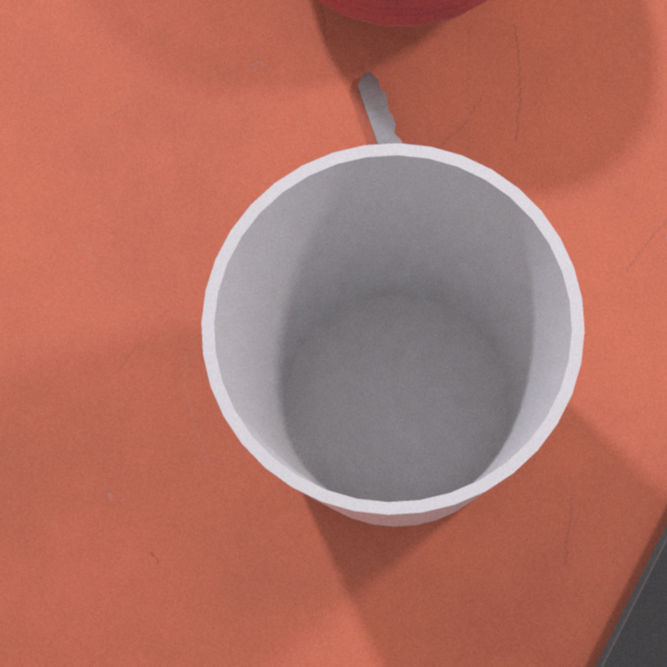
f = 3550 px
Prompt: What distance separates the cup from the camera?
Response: 929 mm

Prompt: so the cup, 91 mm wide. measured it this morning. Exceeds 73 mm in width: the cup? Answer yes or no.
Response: Yes

